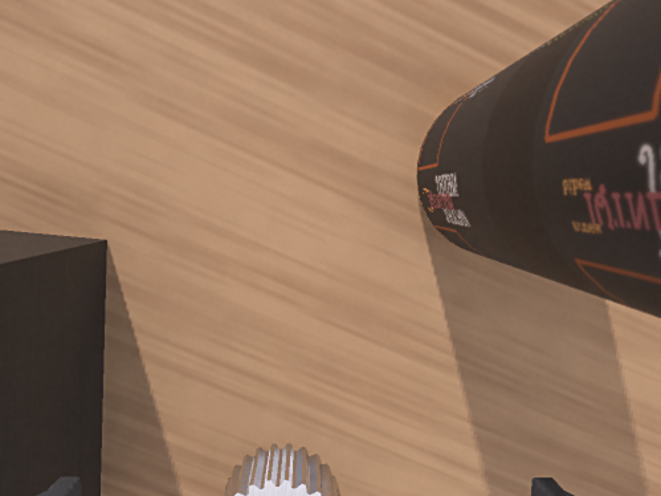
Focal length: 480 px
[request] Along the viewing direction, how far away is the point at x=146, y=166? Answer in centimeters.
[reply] The point at x=146, y=166 sits about 15 cm away.
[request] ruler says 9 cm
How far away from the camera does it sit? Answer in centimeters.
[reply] That's 9 cm.
